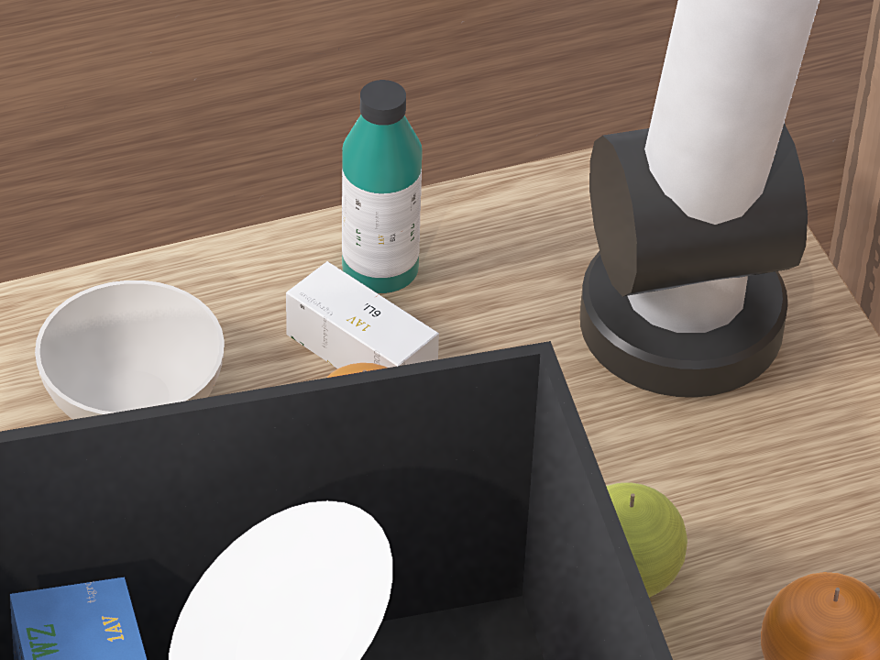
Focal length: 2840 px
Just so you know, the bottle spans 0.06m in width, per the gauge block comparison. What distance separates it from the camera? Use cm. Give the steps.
Actual span ≈ 6.0 cm (given)
Edge pixels: (342, 185), (421, 187)
Span in pixels = √((421 − 342)² + (187 − 185)²) = 79 px
Depth = focal length × actual span / span in pixels = 2840 × 6.0 / 79 = 215.7 cm
